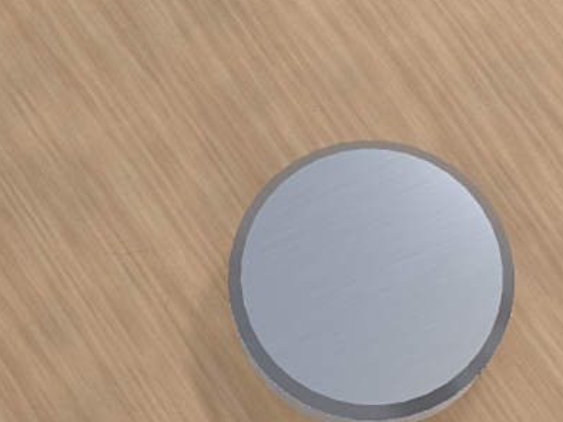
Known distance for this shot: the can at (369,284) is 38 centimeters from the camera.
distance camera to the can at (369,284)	38 centimeters
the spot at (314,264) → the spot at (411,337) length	3 centimeters
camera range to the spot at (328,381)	37 centimeters
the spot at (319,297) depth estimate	38 centimeters
